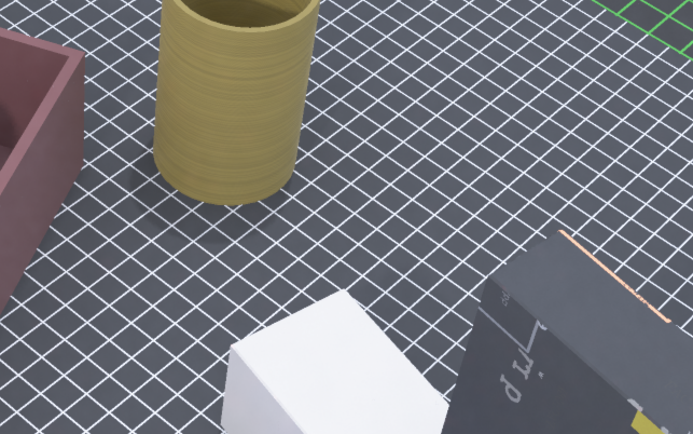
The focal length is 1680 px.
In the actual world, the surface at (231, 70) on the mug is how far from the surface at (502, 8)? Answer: 24.2 cm.
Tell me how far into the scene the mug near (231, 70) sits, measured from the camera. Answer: 75.3 cm.
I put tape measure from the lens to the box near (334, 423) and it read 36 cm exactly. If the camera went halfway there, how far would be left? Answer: 18 cm.
